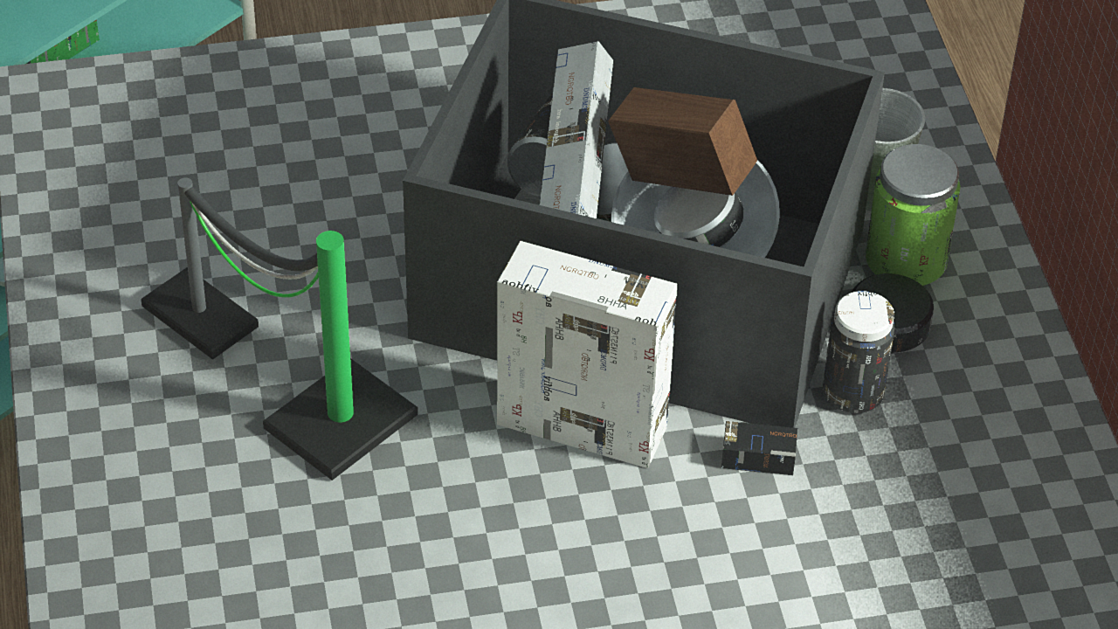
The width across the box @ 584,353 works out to 0.17 m.
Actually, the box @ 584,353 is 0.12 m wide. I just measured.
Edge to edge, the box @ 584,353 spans 0.12 m.
